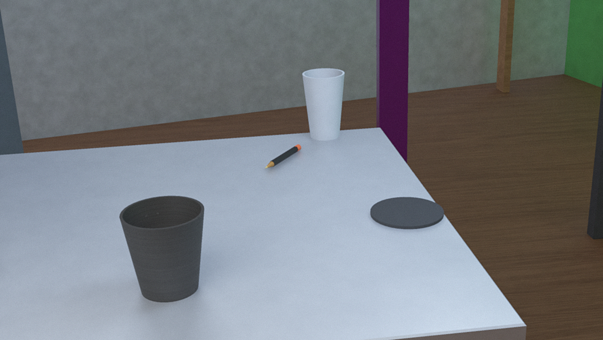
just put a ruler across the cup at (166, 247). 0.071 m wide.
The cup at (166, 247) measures 0.071 m across.
